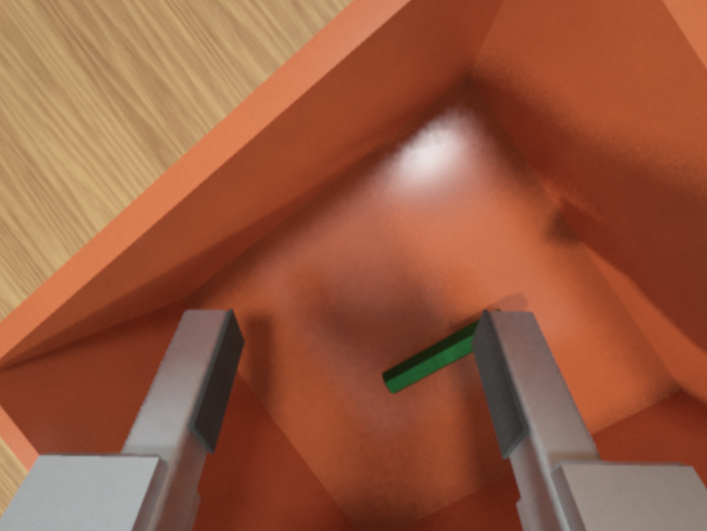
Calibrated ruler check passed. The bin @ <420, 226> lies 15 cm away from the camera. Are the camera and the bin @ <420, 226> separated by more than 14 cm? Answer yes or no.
yes

